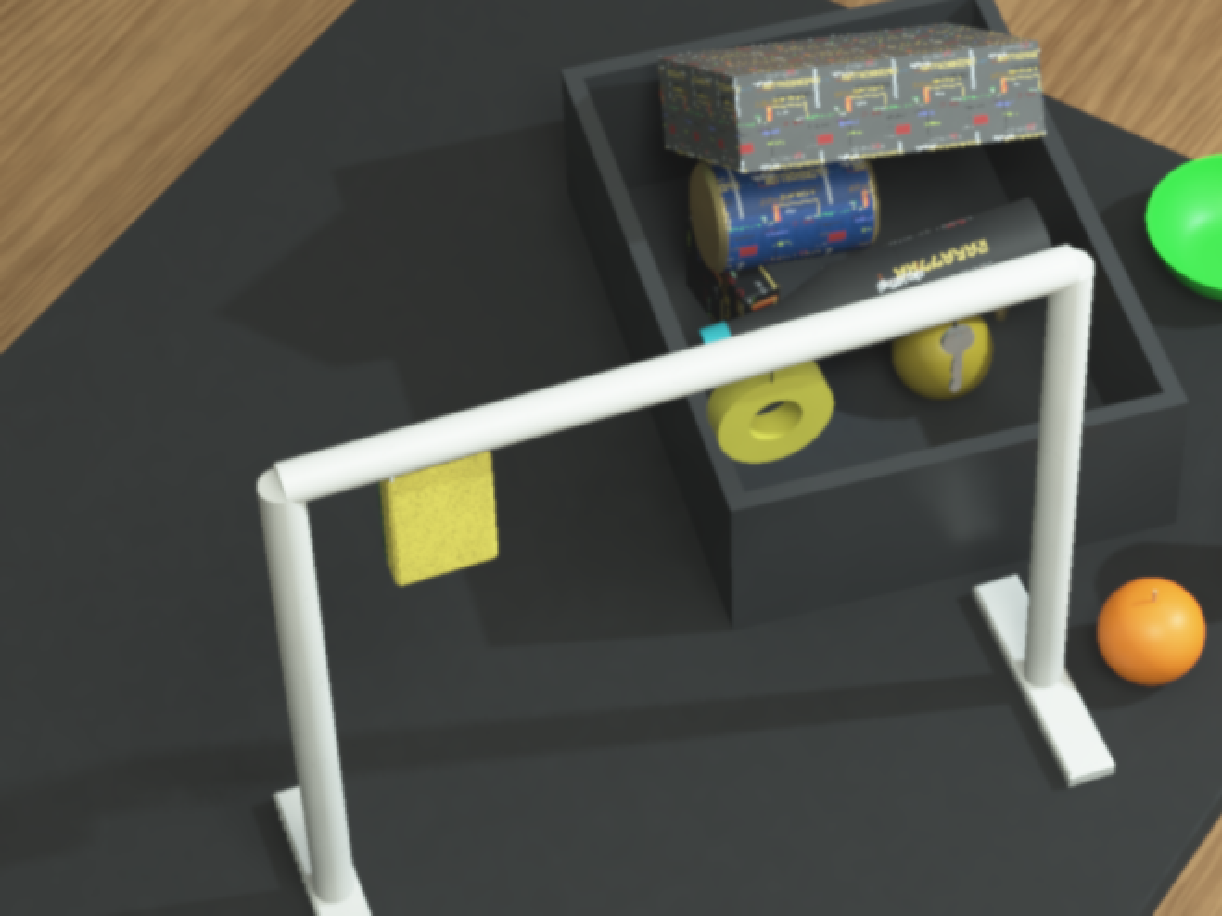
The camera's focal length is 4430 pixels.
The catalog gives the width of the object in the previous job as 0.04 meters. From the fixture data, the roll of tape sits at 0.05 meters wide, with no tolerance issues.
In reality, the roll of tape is 0.05 meters wide.
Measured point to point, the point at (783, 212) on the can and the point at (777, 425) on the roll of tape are 0.28 meters apart.
